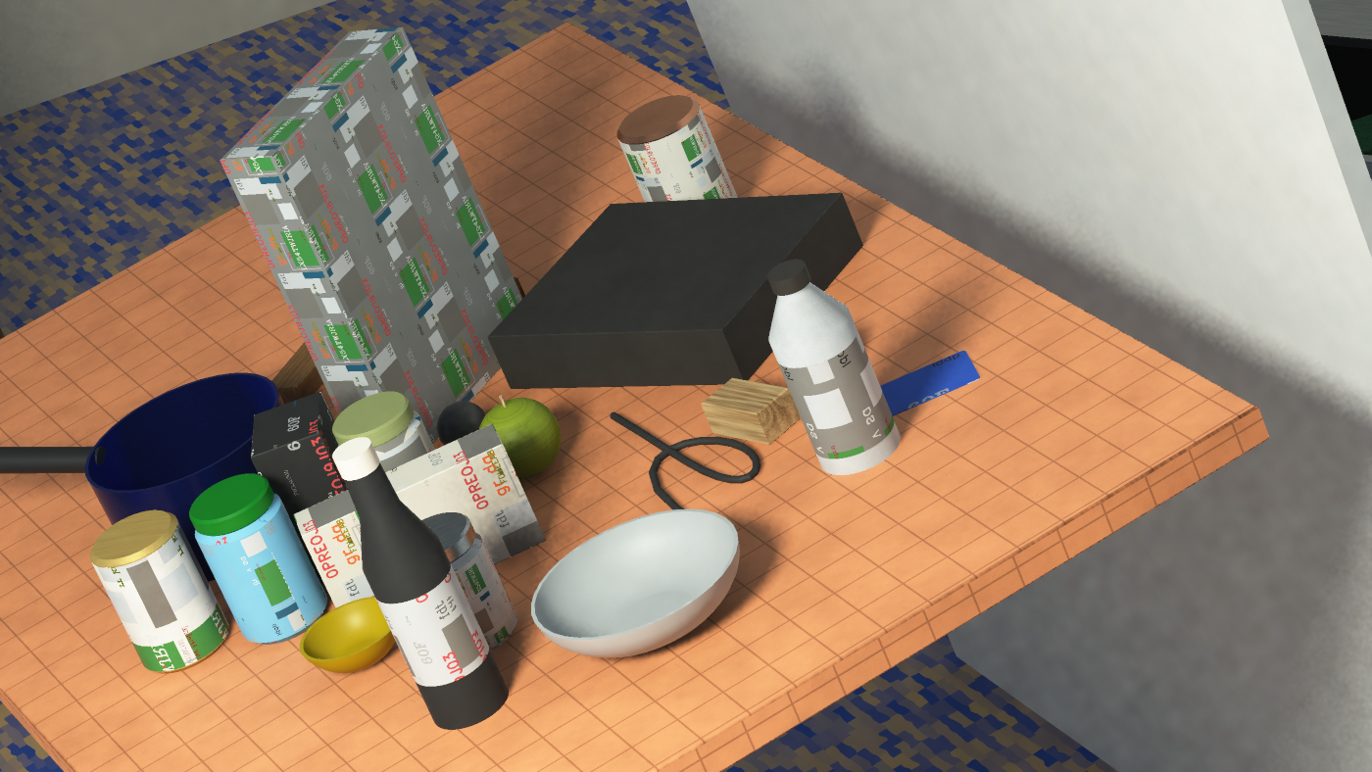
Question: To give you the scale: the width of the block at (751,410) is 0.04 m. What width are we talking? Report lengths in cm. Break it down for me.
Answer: Real size ≈ 4.0 cm (from the question)
No estimate is needed, so the answer is 4.0 cm.
